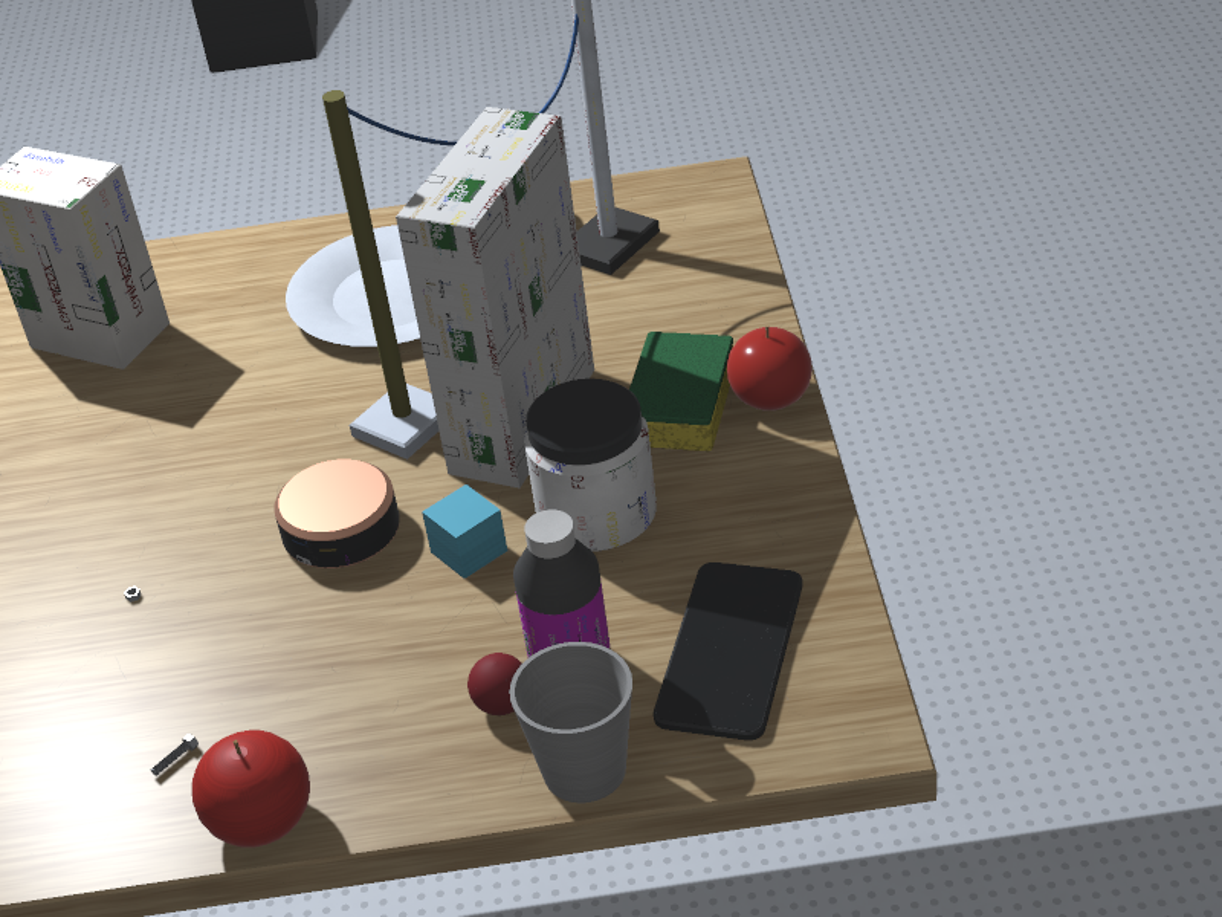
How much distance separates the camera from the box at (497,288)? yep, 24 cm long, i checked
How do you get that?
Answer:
Real size ~ 24.0 cm, as given
Edges: (473, 124), (520, 487)
Apparent size = sqrt((520 - 473)**2 + (487 - 124)**2) = 366 px
Focal length ~ 1920 px
Distance from the camera = focal length * real size / apparent size = 1920 * 24.0 / 366 = 125.9 cm
